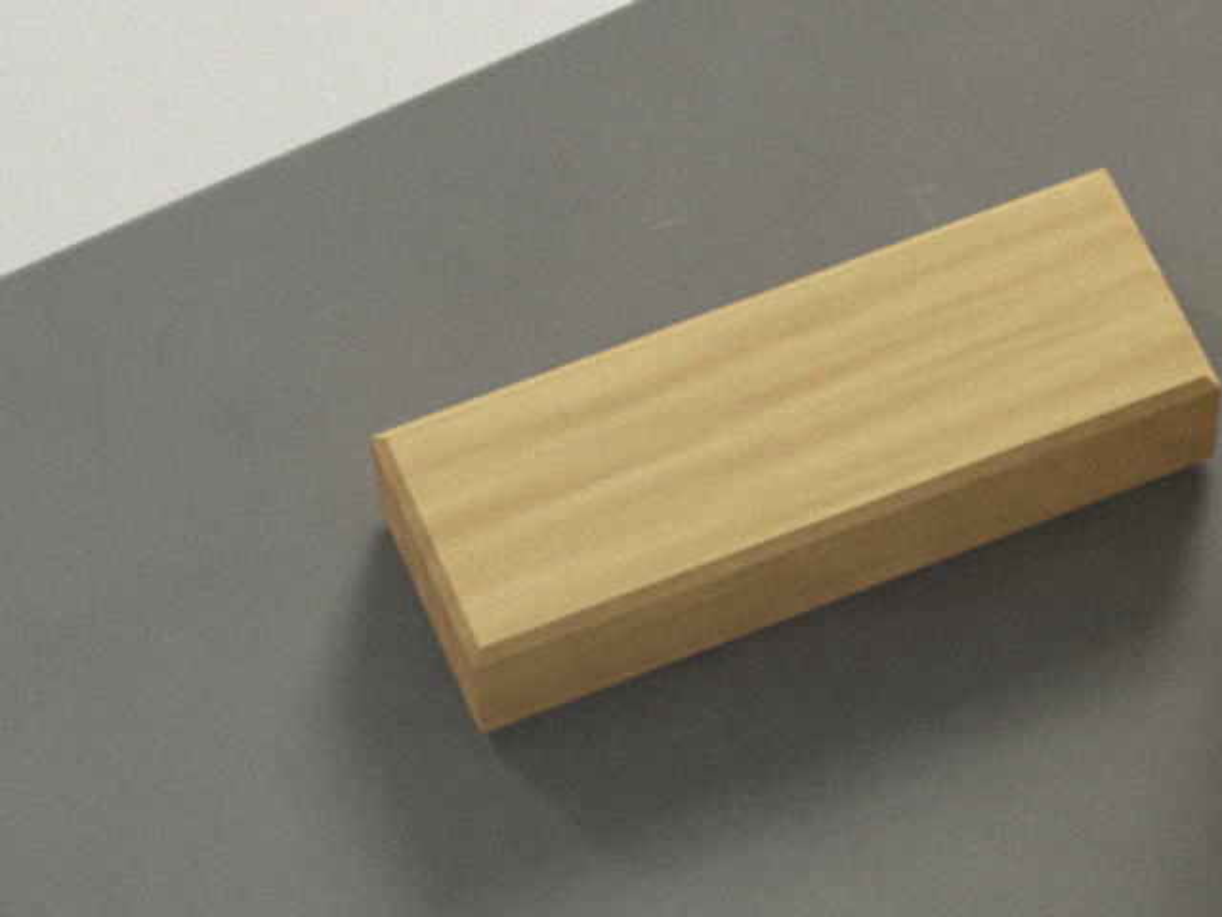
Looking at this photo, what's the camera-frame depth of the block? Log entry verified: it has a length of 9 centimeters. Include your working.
True size ≈ 9.0 cm (given)
Edges: (418, 589), (1175, 301)
Size in the image = sqrt((1175 - 418)^2 + (589 - 301)^2) = 810 px
Focal length ≈ 5880 px
Distance from the camera = focal length * true size / size in the image = 5880 * 9.0 / 810 = 65.3 cm
